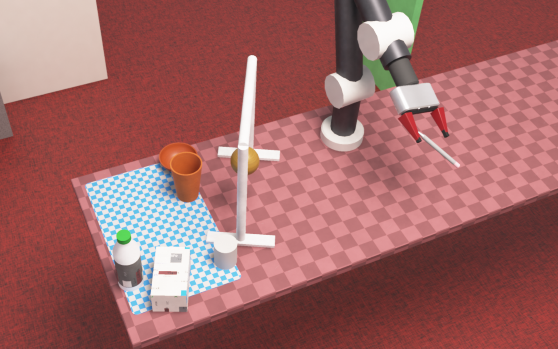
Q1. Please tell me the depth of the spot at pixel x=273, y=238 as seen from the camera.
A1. ~1.72 m

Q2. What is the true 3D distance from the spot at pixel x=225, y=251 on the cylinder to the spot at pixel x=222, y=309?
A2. ~0.13 m

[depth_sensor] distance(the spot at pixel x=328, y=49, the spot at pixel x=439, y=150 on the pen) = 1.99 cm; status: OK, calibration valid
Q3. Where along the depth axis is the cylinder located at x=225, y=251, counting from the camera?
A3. ~1.63 m

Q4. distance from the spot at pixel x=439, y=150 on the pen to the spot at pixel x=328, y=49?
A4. 1.99 cm can't be right. It looks like about 1.99 m.

